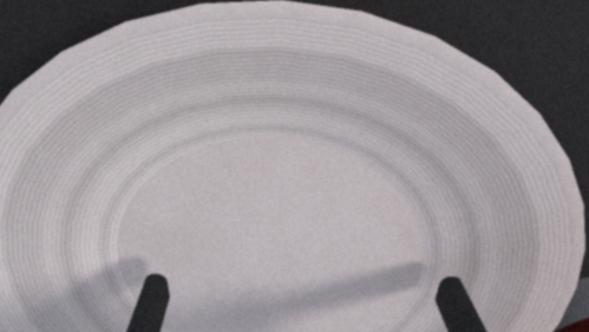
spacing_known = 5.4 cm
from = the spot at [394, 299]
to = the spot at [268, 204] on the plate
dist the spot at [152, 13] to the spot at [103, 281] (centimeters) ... 8.1
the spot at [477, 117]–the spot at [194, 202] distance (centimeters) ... 7.2
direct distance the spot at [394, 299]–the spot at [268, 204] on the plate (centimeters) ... 5.4
